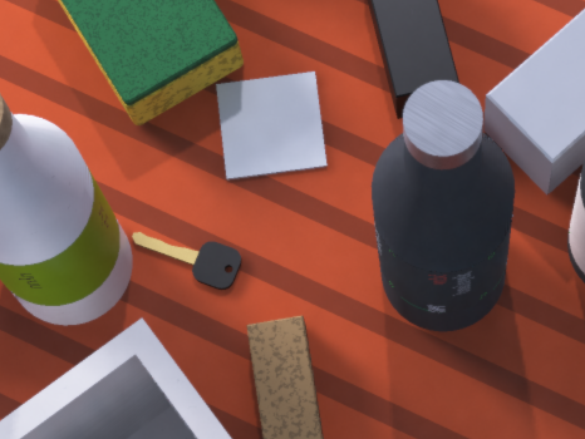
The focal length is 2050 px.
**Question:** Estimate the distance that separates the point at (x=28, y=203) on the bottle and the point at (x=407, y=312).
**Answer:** 211mm

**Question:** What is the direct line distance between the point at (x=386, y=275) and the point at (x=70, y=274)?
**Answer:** 142mm

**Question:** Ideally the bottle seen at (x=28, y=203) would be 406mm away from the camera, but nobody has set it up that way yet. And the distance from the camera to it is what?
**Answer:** 836mm

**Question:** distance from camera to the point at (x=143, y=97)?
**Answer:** 983mm

